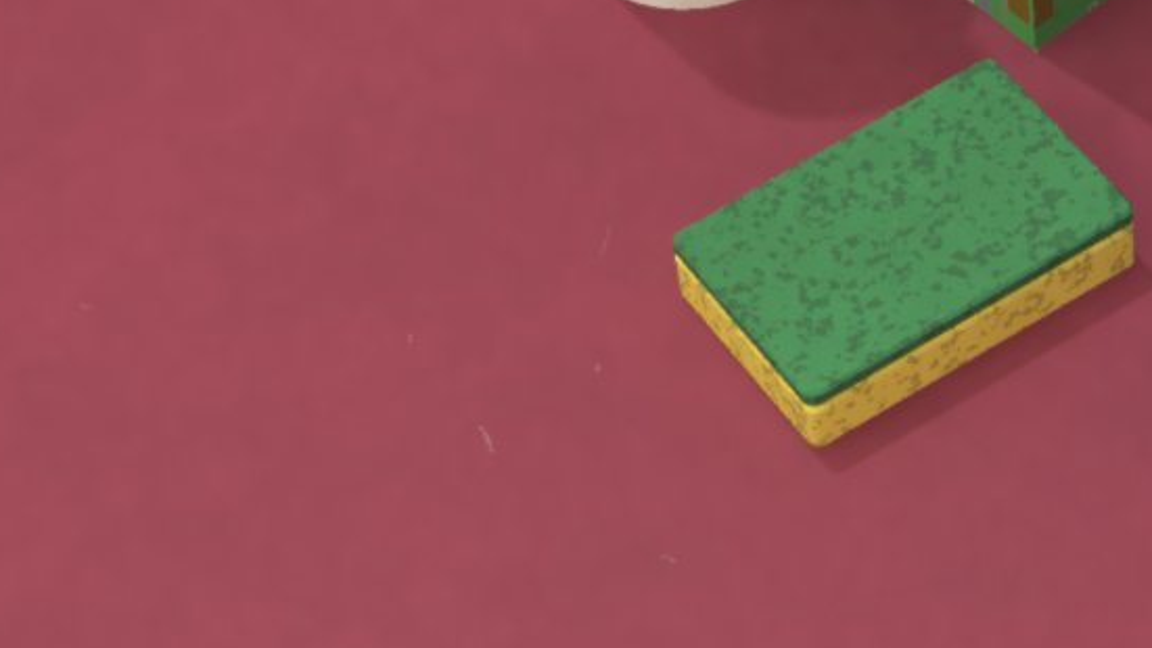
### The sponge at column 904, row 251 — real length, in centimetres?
11.1cm

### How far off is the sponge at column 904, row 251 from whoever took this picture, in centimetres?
118.9cm

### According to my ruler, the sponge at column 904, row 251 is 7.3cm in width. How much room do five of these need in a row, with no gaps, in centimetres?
36.5cm

